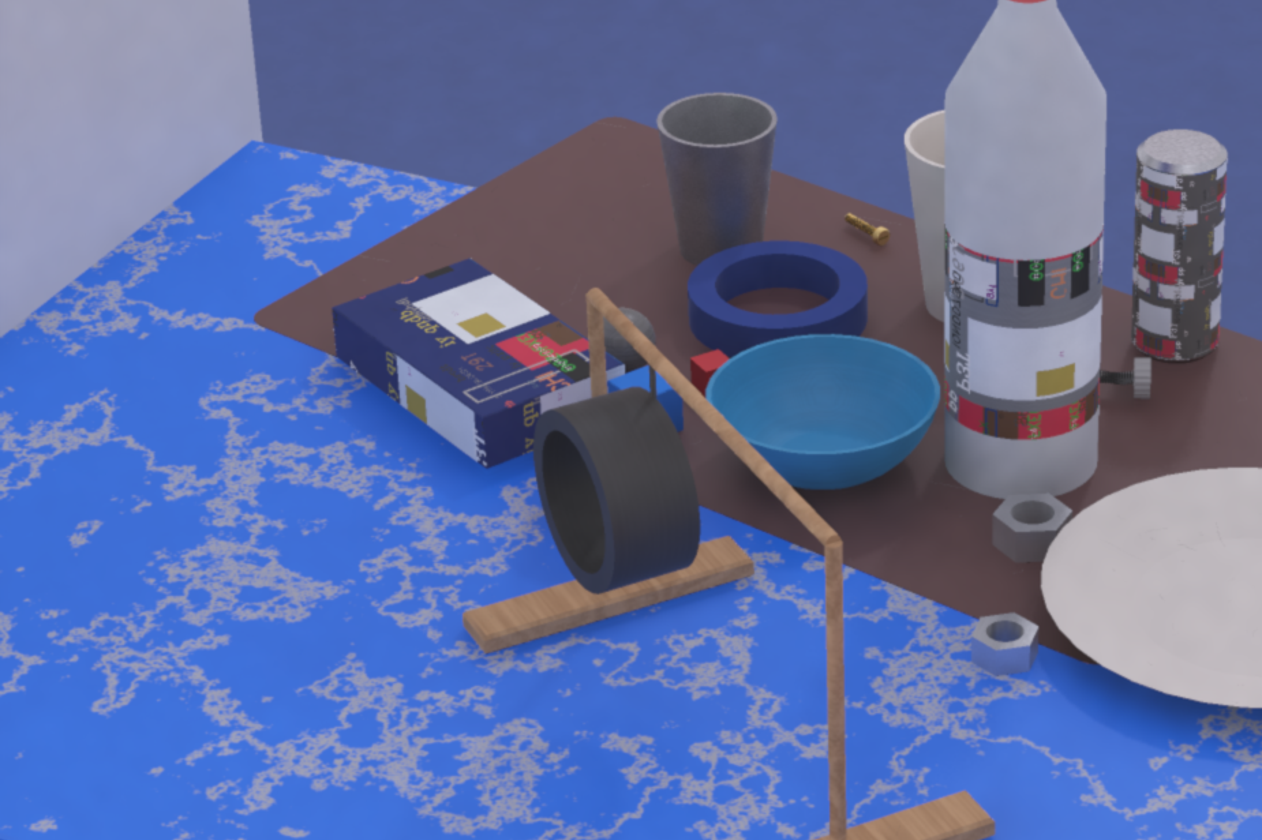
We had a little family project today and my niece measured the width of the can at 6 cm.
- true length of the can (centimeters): 16
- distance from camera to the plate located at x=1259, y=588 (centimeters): 248
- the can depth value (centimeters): 267
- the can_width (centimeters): 6
